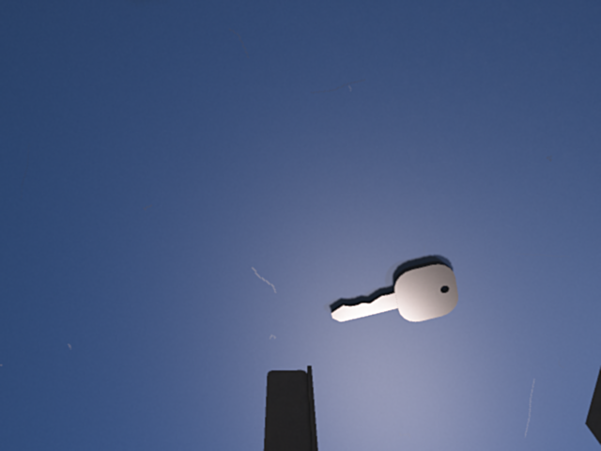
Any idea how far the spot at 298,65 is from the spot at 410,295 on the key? 11 cm
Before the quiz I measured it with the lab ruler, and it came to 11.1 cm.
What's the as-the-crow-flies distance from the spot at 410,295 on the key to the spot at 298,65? 11.1 cm
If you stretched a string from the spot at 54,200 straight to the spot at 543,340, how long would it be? 22.9 cm
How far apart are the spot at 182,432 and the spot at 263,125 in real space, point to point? 16.2 cm
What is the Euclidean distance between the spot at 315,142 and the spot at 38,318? 14.6 cm
